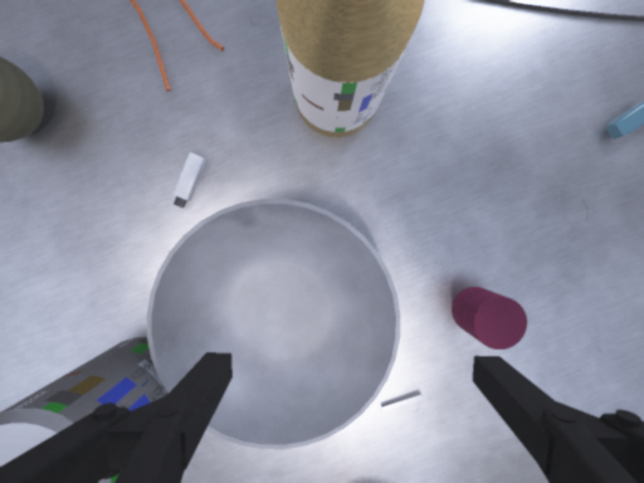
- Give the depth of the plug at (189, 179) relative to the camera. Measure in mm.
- Roughly 248 mm from the viewpoint.
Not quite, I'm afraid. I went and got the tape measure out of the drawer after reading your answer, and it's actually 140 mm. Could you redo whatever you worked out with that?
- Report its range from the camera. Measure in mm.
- 140 mm from the camera.
